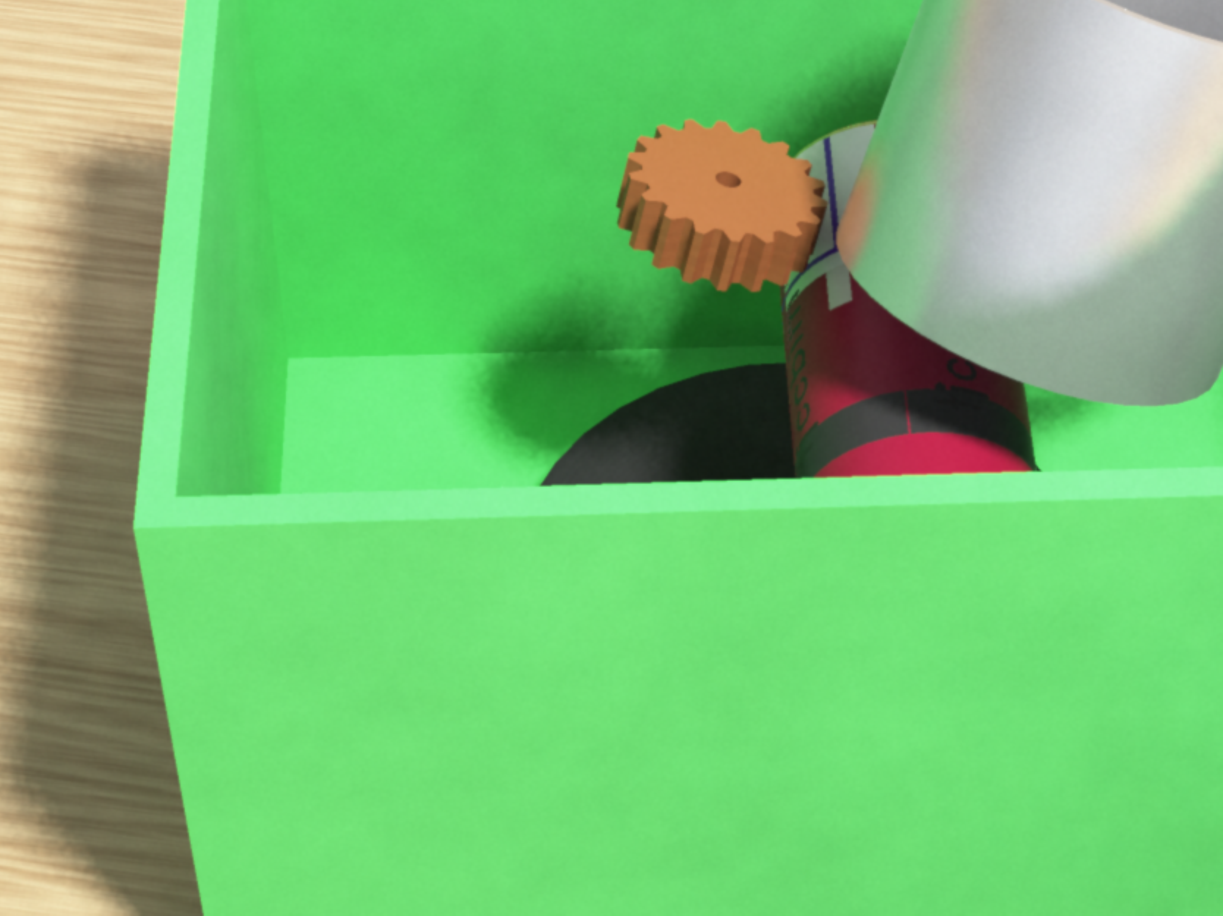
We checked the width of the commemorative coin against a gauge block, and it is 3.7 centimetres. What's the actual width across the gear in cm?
4.5 centimetres
